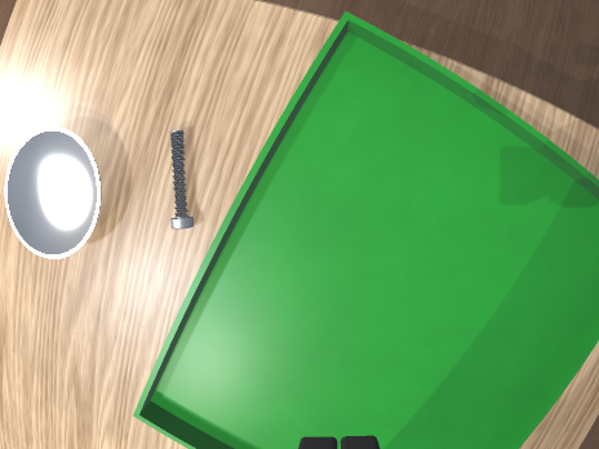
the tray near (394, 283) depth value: 0.271 metres
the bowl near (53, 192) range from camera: 0.287 metres
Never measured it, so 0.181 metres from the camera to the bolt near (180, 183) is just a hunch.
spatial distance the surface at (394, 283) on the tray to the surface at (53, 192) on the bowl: 0.262 metres
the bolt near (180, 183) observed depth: 0.268 metres
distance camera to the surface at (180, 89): 0.273 metres
